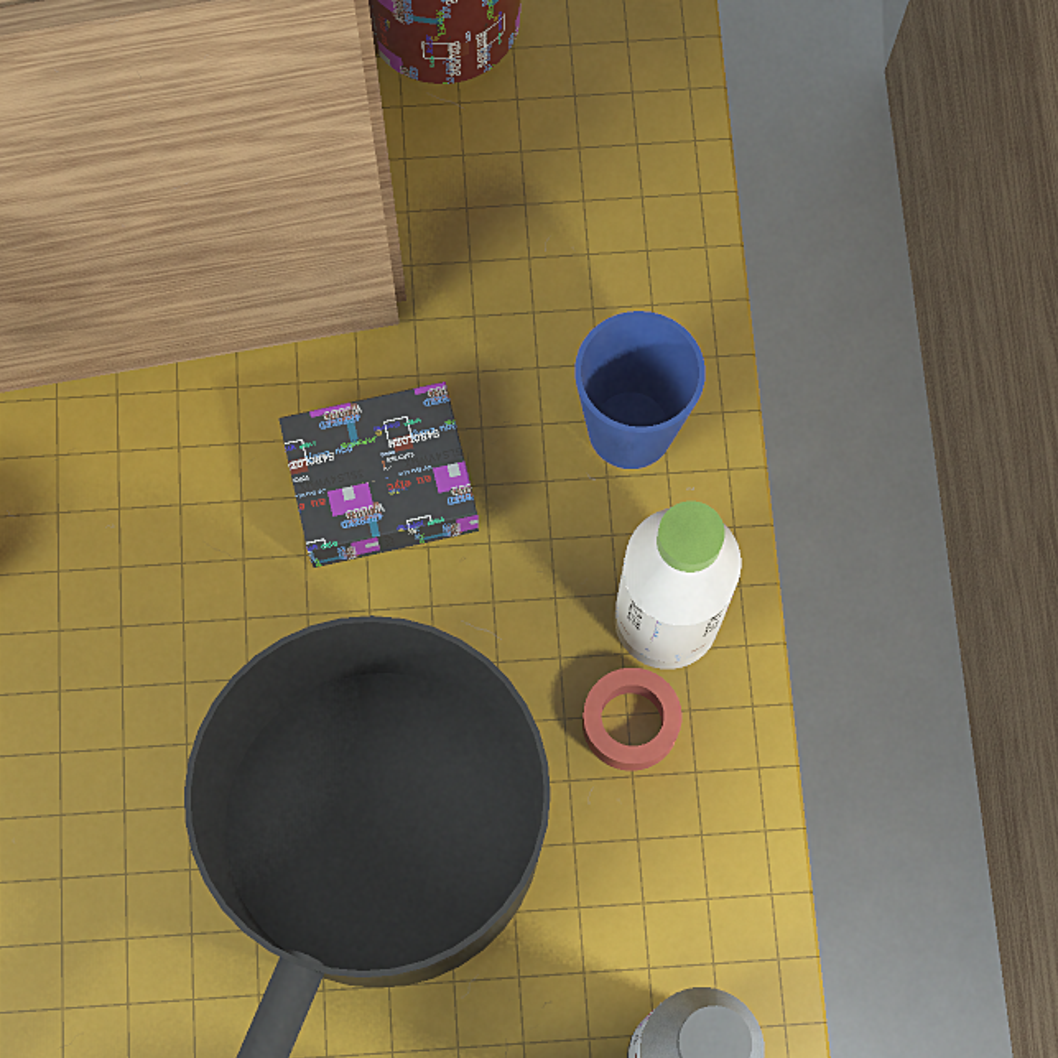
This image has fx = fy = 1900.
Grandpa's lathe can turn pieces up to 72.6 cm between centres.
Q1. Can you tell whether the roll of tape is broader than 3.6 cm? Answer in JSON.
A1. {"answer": true}

